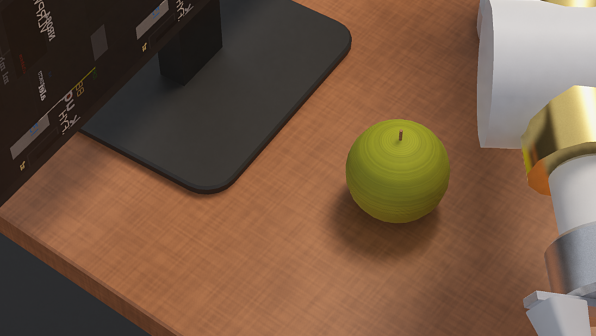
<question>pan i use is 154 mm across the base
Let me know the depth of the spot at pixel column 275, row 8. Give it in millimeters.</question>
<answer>About 1145 mm.</answer>
